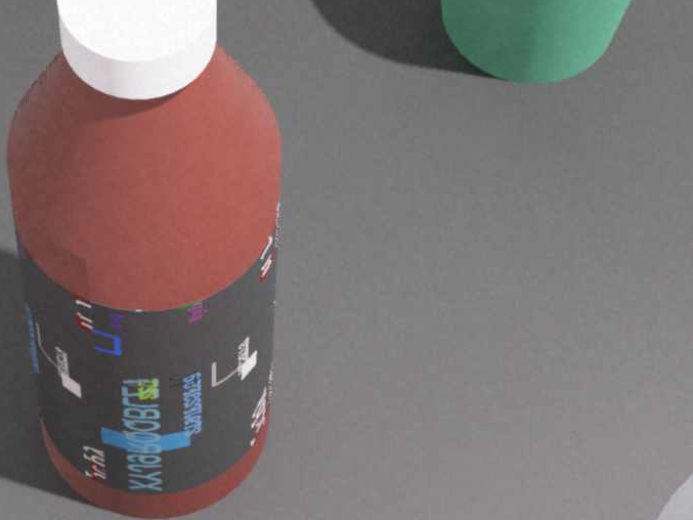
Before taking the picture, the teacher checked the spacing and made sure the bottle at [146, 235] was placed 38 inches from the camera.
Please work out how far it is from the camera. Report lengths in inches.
38 inches.
